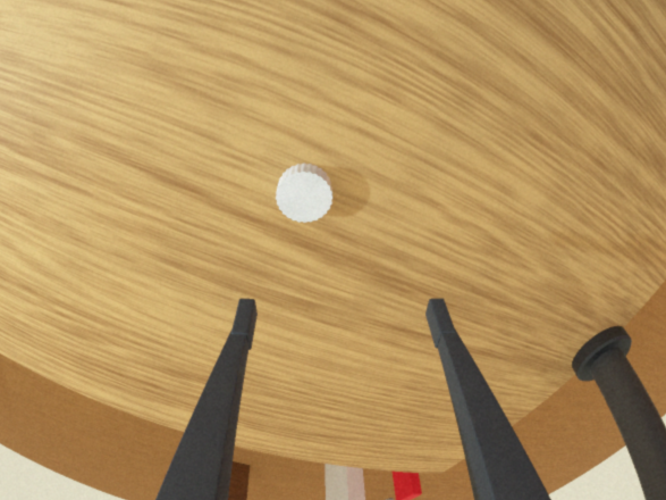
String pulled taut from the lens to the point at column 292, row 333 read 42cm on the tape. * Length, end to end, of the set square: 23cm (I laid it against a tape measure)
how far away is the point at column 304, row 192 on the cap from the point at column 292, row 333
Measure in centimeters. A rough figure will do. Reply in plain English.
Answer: Straight-line distance, the point at column 304, row 192 on the cap to the point at column 292, row 333: 19cm.
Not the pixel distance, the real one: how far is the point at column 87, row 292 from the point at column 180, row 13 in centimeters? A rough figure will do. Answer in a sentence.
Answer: Between the point at column 87, row 292 and the point at column 180, row 13, the distance is 34cm.
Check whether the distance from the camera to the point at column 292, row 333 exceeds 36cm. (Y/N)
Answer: Y
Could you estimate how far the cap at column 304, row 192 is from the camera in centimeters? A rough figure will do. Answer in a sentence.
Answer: The depth at the cap at column 304, row 192 is 30cm.
